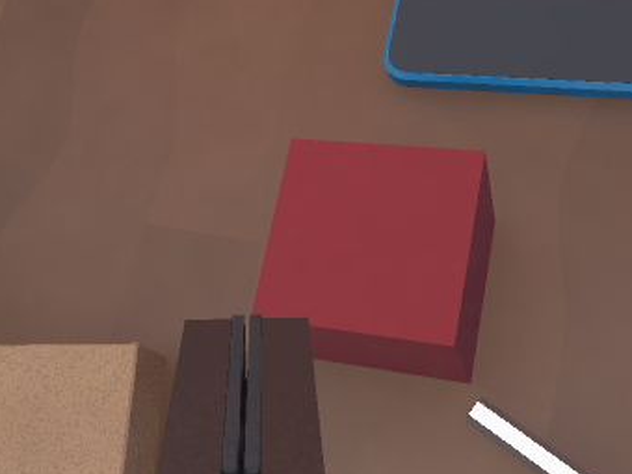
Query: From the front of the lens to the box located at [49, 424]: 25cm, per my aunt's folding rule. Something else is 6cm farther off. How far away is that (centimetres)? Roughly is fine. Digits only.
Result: 31
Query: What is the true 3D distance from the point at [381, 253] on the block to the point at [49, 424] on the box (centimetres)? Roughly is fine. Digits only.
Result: 12
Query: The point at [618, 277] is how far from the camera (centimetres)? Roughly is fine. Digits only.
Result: 24
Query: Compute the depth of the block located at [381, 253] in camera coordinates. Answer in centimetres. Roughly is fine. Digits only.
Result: 21
